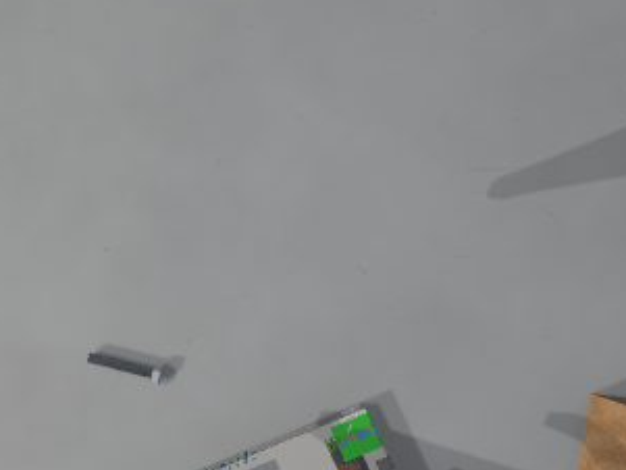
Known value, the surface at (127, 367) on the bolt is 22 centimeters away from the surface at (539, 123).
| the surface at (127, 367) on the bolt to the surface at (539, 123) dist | 22 centimeters |
